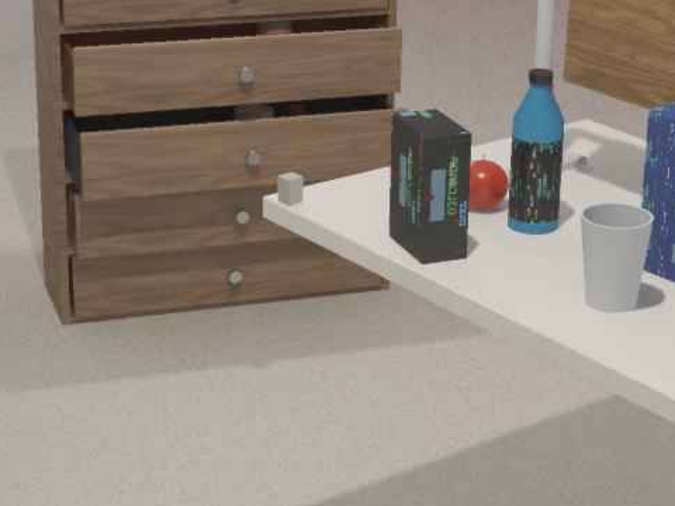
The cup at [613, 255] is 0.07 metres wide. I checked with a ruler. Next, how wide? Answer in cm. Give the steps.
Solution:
Physical span ≈ 7.0 cm (given)
Answer: 7.0 cm
